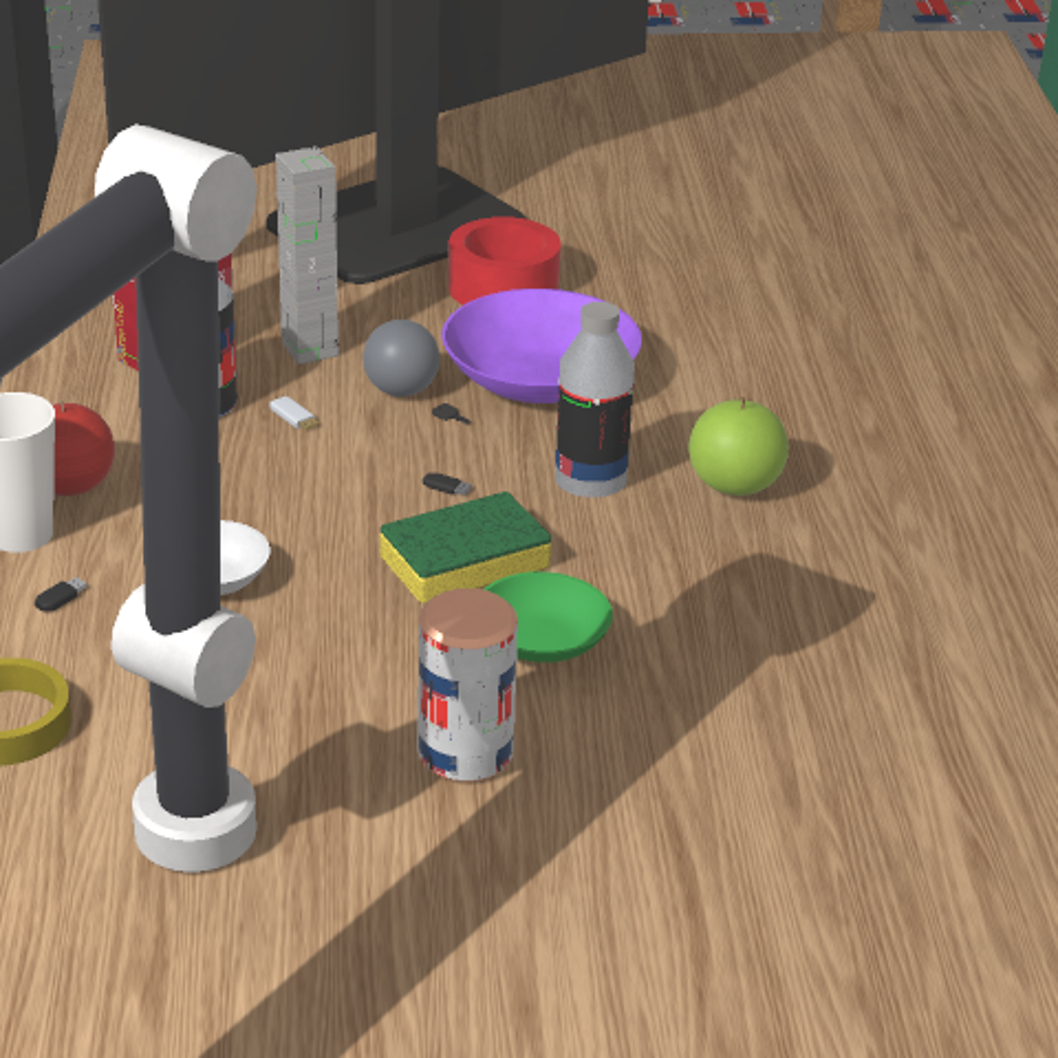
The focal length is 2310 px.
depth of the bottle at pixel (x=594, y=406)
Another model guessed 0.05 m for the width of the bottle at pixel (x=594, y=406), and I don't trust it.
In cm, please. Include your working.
Physical span: about 5.8 cm
Edges: (558, 397), (630, 402)
Span in the image = sqrt((630 - 558)^2 + (402 - 397)^2) = 72 px
Distance from the camera = focal length * physical span / span in the image = 2310 * 5.8 / 72 = 186.1 cm
